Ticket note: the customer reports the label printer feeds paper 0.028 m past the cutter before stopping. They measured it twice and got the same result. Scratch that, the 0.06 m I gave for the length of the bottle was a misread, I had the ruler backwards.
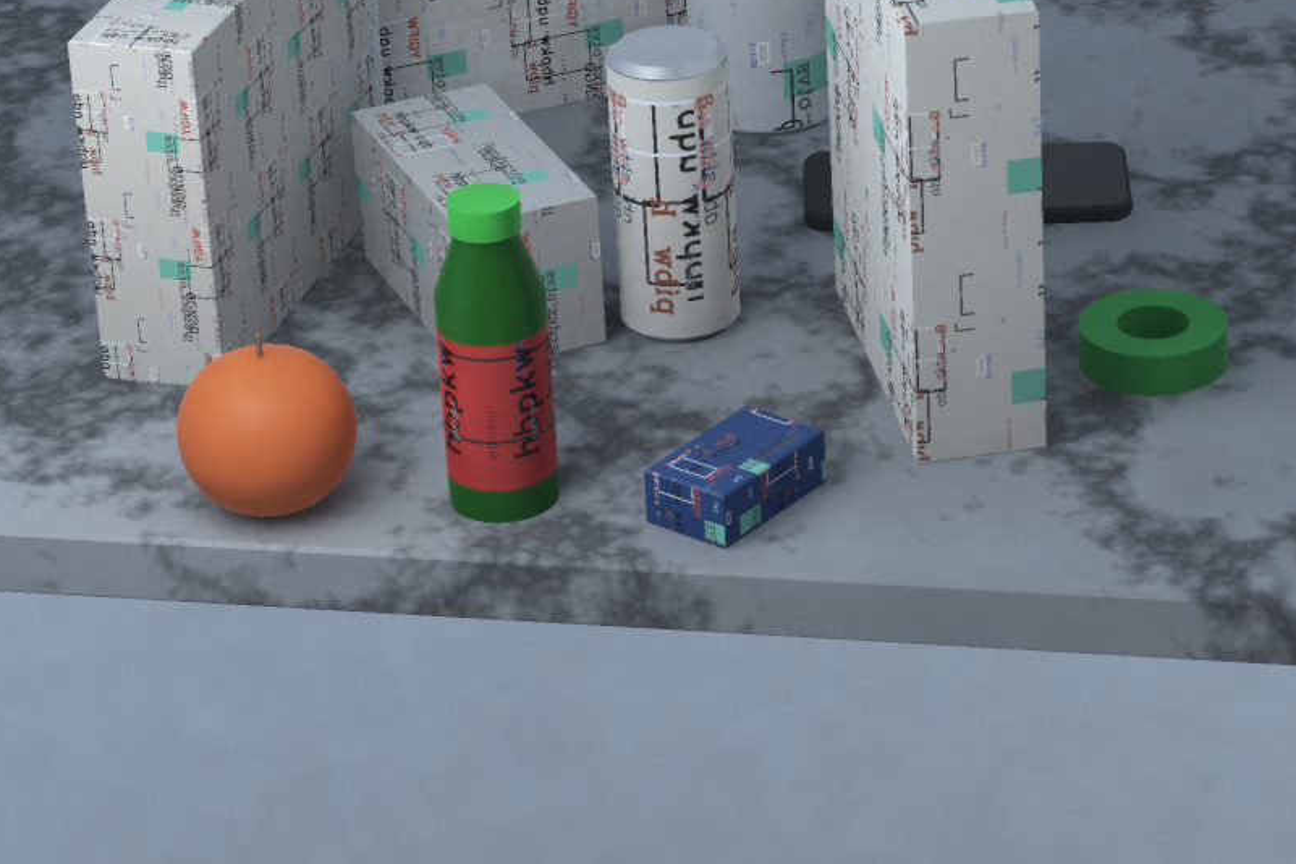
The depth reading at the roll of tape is 2.15 m.
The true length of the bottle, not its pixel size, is 0.14 m.
